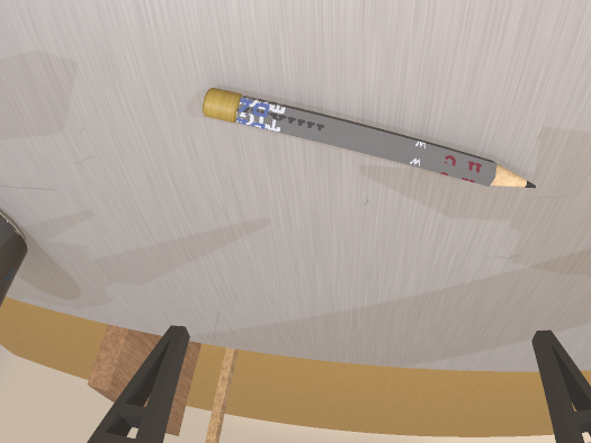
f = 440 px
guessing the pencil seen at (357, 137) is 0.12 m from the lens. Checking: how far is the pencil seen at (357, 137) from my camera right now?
Somewhere near 0.141 m.

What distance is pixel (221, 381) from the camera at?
Looks like 2.364 m.

